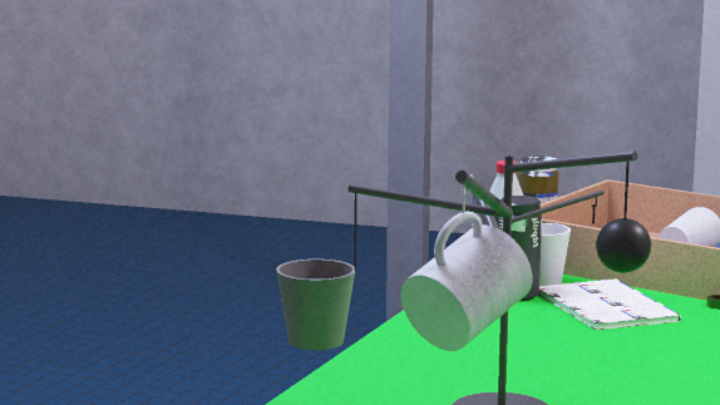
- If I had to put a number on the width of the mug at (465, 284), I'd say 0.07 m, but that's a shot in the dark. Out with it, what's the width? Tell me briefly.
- About 0.09 m across.
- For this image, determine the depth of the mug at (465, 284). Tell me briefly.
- Around 1.79 m.
